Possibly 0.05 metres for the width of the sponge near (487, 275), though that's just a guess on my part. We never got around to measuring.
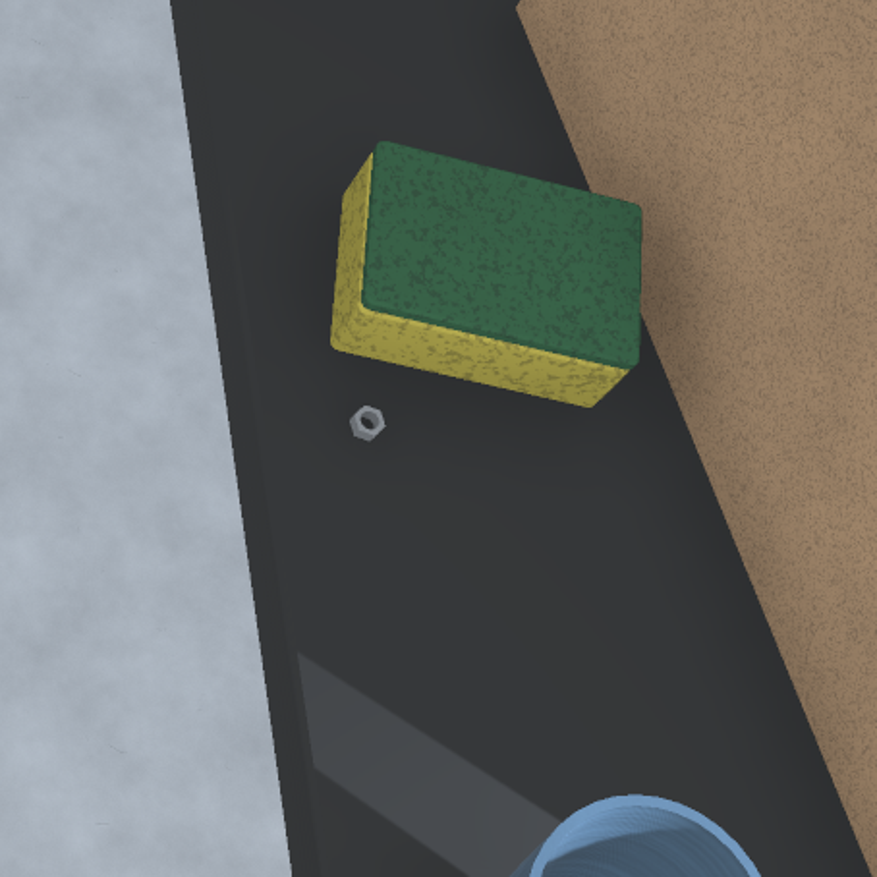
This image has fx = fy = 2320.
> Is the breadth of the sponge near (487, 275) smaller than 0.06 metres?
no
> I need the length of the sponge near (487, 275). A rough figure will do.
about 0.1 metres
